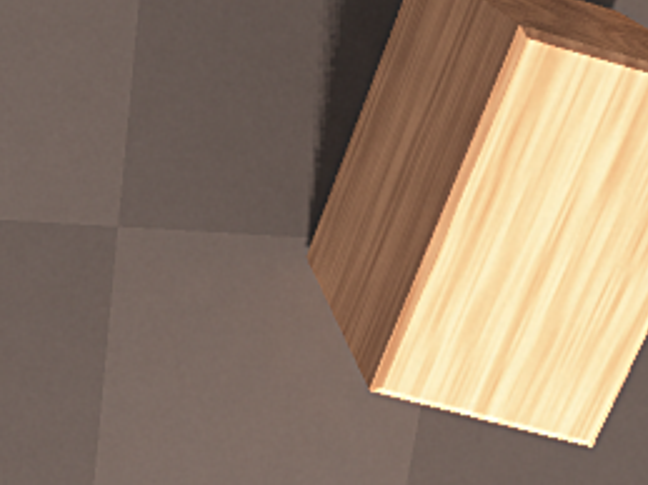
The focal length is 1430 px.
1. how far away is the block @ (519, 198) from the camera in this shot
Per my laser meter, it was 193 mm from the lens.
193 mm.
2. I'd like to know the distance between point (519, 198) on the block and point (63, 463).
103 mm.
